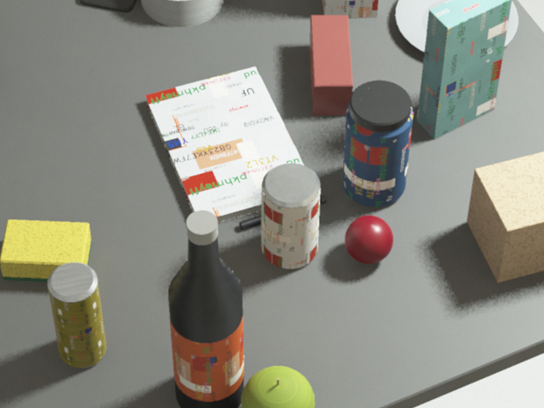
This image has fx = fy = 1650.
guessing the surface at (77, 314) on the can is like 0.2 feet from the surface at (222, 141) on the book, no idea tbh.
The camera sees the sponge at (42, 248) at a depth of 6.2 feet.
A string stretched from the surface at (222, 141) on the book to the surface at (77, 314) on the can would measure 1.2 feet.
